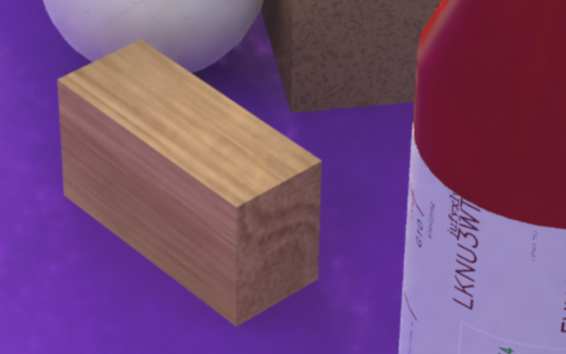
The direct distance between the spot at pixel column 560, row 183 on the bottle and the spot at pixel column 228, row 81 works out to 24.4 cm.
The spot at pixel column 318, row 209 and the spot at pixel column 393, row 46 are 8.1 cm apart.
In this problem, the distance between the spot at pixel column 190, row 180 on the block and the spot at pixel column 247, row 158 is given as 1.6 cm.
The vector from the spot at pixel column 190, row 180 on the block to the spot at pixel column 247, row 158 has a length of 1.6 cm.
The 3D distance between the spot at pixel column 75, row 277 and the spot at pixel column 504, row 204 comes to 18.7 cm.
